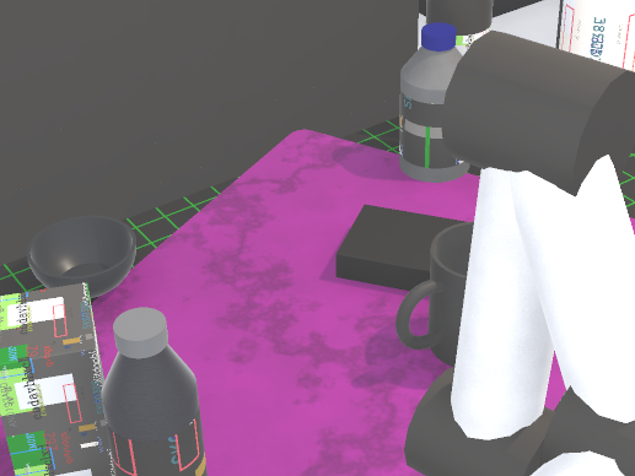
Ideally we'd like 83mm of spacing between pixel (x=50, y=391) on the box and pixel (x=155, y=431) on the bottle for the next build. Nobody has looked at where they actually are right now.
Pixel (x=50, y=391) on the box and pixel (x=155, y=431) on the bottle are 85mm apart.
